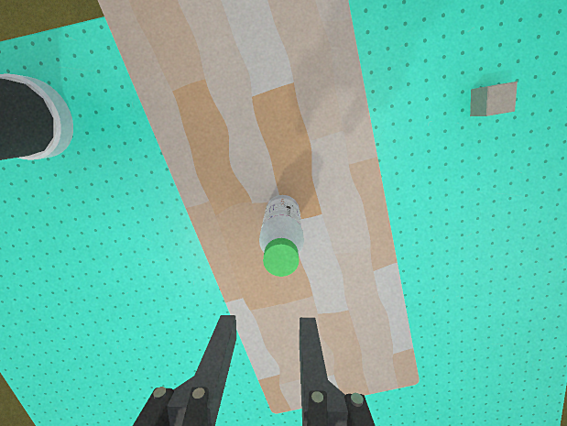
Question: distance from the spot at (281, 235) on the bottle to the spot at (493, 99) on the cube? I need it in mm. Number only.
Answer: 263

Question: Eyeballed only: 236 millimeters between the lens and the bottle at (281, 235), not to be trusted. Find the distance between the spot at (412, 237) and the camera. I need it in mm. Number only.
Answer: 373

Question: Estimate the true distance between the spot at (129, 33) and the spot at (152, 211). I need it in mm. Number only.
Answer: 199

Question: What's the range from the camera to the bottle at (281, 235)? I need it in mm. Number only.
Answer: 247

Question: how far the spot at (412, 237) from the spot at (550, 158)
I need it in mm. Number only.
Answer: 183

